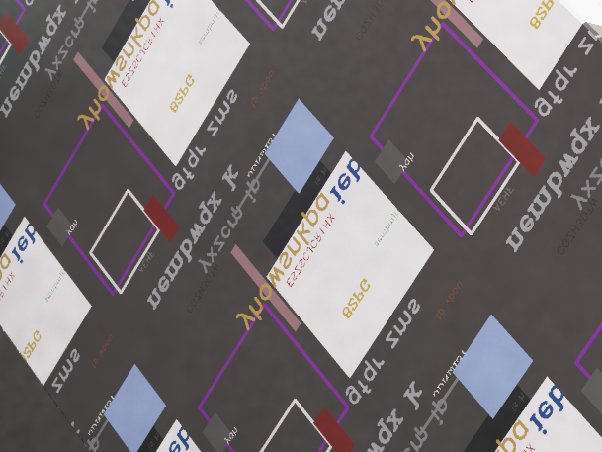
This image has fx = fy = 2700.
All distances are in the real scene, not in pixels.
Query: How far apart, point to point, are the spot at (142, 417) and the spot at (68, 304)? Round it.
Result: About 5 centimeters, straight-line.
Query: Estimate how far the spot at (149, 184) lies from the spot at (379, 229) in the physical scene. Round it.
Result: Around 9 centimeters.
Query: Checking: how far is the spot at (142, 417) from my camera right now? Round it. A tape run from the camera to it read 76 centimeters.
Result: The camera is 76 centimeters from the spot at (142, 417).
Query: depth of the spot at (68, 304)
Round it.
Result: 79 centimeters.
